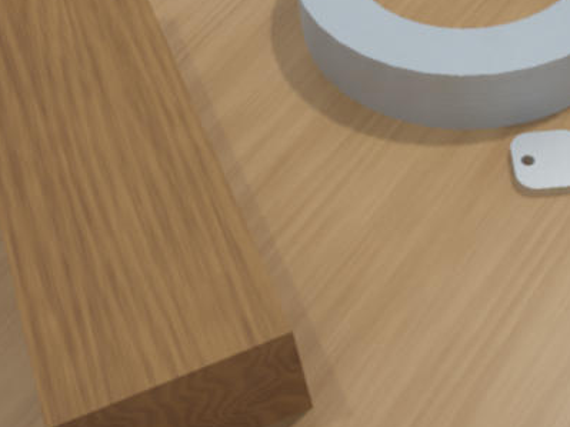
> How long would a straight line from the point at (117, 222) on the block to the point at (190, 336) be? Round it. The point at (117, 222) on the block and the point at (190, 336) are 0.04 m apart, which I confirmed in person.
Measured in 3D, the distance from the point at (117, 222) on the block to the point at (190, 336) is 0.04 m.
